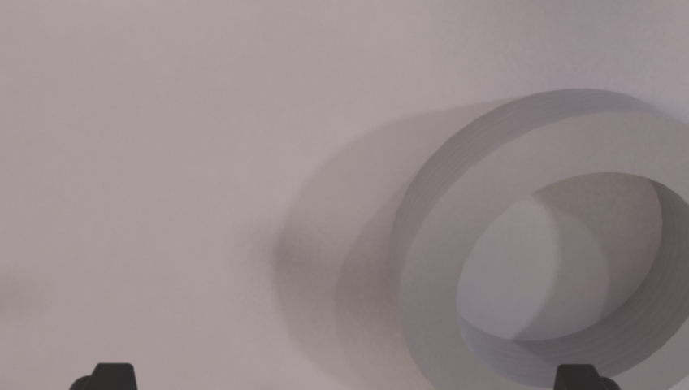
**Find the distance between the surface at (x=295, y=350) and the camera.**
207 mm

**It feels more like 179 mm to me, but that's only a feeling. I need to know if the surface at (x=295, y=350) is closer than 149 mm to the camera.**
no

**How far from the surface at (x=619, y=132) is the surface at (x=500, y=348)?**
87 mm

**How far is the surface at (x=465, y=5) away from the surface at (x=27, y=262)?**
154 mm

